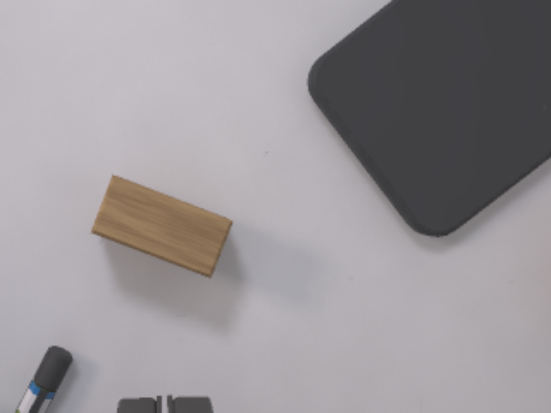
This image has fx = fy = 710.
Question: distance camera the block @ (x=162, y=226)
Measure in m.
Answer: 0.204 m

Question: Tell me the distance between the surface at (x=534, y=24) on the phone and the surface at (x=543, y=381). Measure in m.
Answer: 0.116 m

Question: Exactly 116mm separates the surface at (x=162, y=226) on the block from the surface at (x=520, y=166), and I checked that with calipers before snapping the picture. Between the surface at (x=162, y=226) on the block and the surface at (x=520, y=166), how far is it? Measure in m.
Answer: 0.116 m

